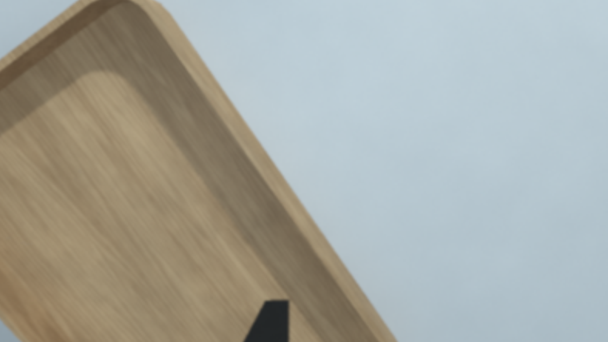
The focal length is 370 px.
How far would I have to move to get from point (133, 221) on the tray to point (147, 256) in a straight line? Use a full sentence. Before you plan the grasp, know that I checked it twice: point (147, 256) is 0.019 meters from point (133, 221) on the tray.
Going straight from point (133, 221) on the tray to point (147, 256) covers 0.019 meters.
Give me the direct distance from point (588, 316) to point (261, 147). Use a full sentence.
Measured in 3D, the distance from point (588, 316) to point (261, 147) is 0.183 meters.
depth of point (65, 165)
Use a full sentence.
Seen from the camera, point (65, 165) lies at a depth of 0.166 meters.
